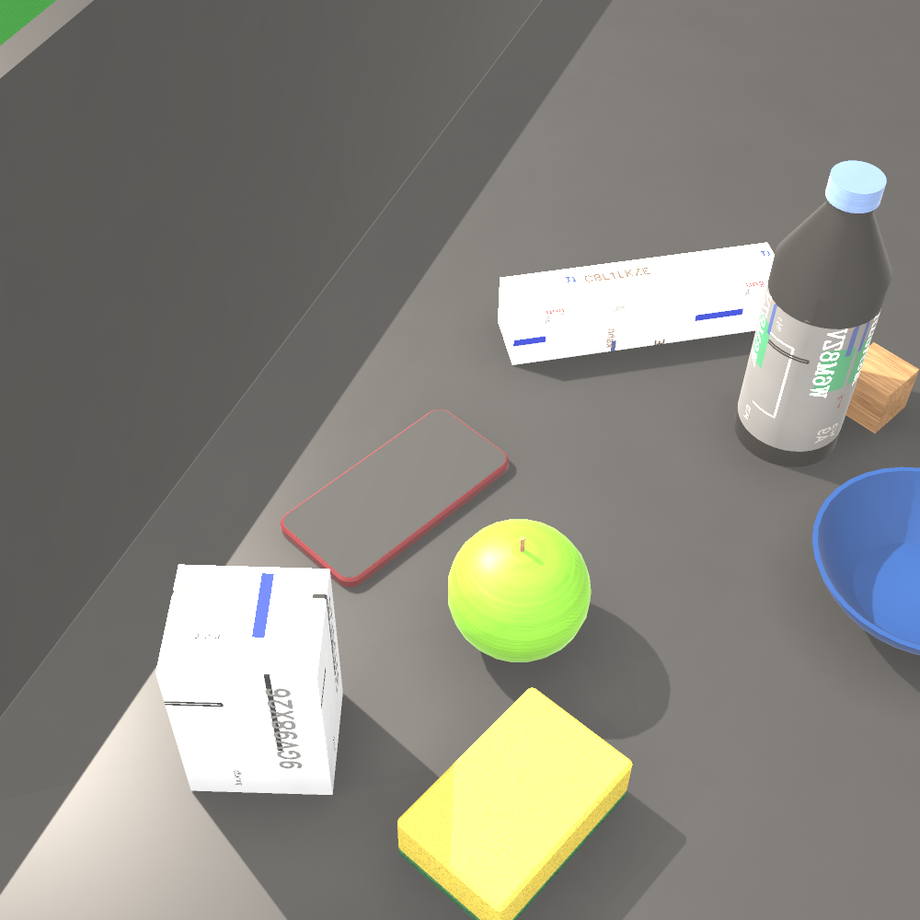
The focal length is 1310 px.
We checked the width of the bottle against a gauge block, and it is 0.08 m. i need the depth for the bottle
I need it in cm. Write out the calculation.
Real size ≈ 8.0 cm (from the question)
Edges: (765, 295), (873, 331)
Size in the image = √((873 - 765)² + (331 - 295)²) = 114 px
Distance = focal length × real size / size in the image = 1310 × 8.0 / 114 = 91.9 cm
